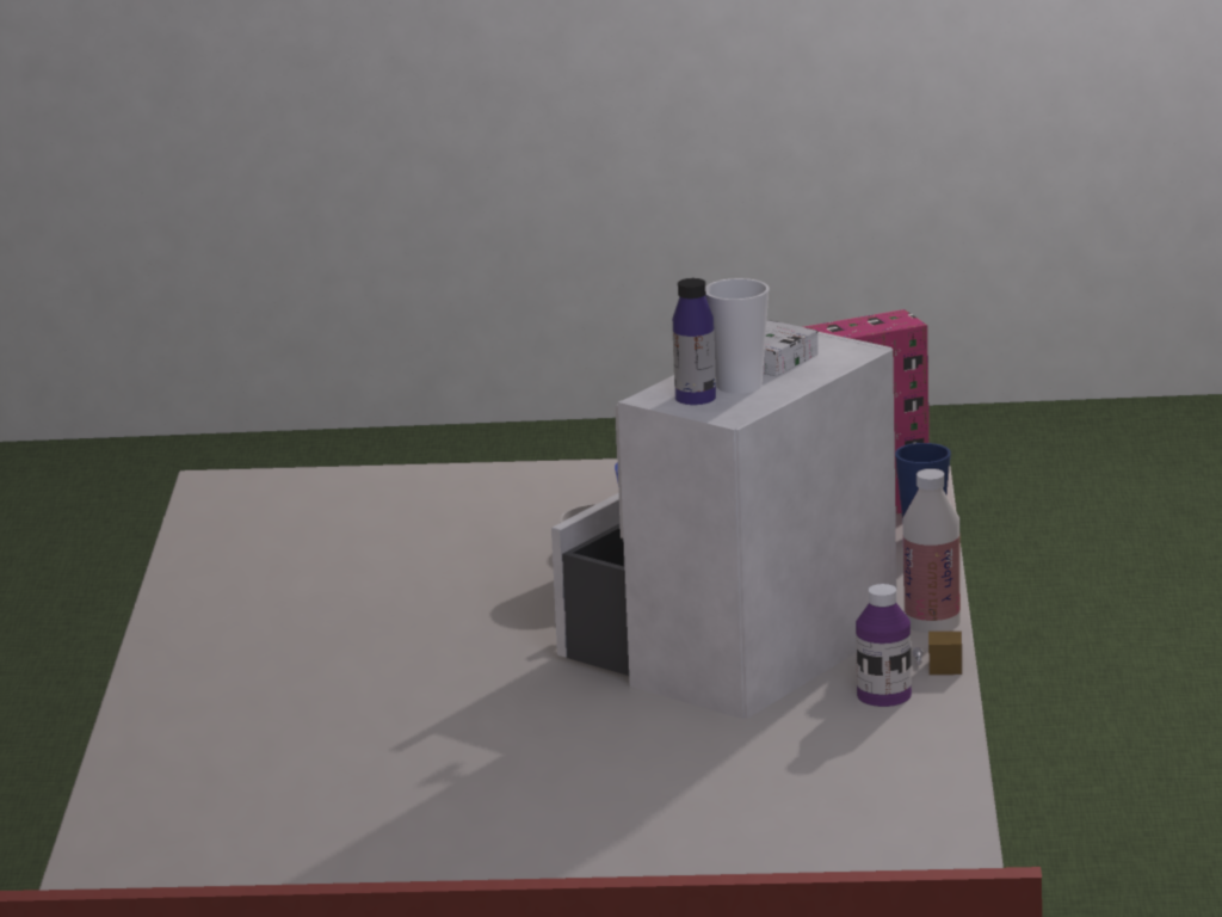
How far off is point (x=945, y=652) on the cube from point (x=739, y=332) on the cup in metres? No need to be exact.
0.4 m
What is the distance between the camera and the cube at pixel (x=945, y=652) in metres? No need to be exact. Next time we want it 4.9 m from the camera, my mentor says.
4.5 m
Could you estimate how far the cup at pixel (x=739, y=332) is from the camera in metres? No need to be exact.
4.4 m
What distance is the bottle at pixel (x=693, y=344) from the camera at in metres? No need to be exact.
4.4 m
